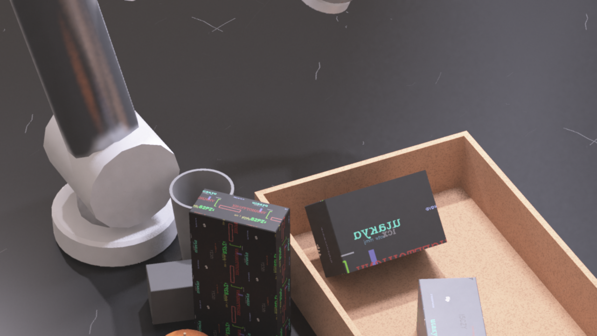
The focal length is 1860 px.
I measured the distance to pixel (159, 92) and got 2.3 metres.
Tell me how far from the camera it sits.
2.3 metres.
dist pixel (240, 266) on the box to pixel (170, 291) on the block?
0.11 metres.
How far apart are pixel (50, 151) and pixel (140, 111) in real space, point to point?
0.25 metres.
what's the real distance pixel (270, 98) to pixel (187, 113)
0.11 metres.
